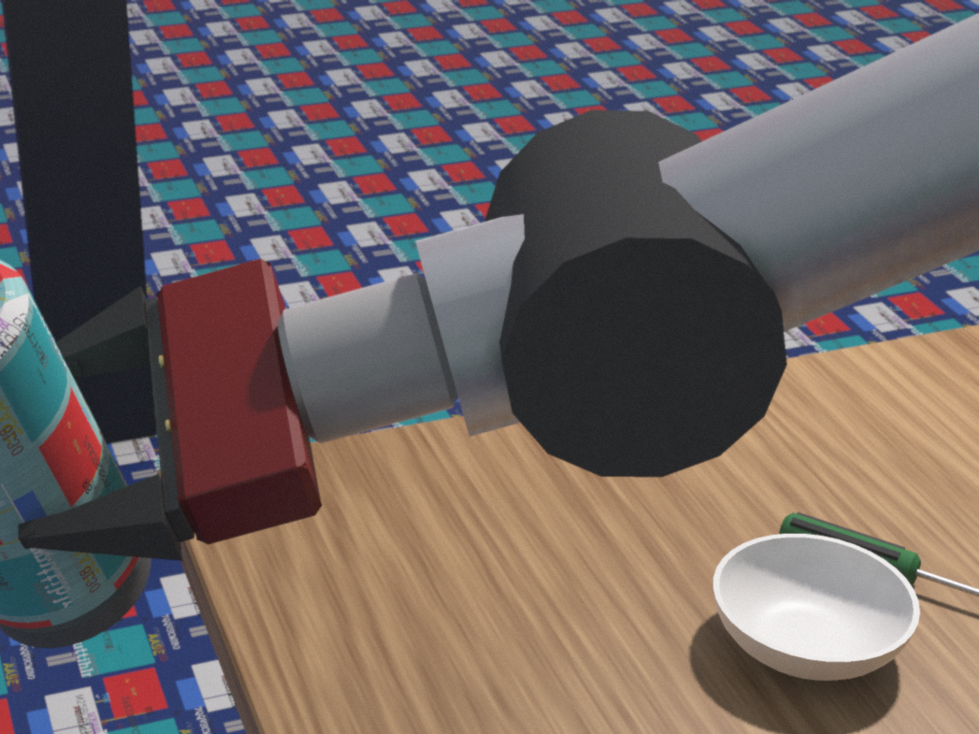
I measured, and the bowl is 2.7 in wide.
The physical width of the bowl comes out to 2.7 in.
